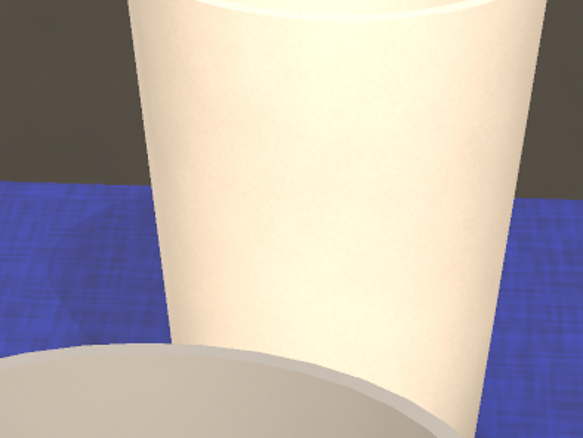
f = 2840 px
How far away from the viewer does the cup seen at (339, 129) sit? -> 479mm.
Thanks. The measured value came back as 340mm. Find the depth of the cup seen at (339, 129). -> 340mm.
